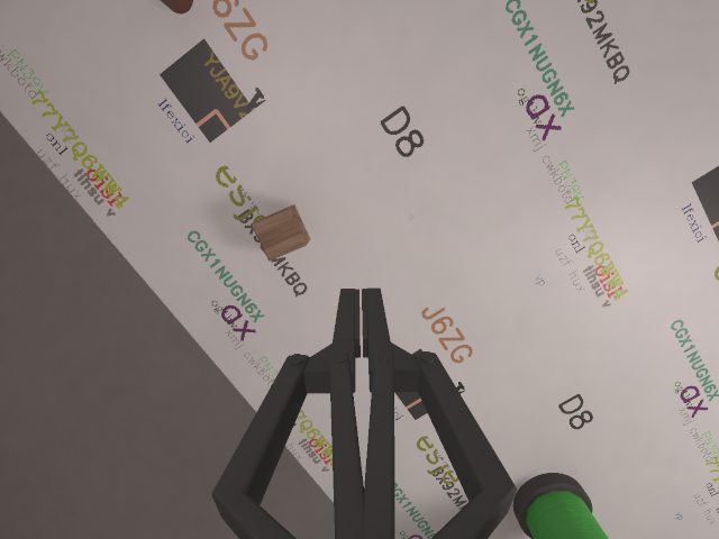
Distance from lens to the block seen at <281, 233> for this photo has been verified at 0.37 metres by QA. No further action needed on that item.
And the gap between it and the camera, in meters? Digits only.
0.37
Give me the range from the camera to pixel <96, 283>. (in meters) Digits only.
1.281
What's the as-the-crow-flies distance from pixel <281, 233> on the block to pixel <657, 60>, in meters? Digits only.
0.394
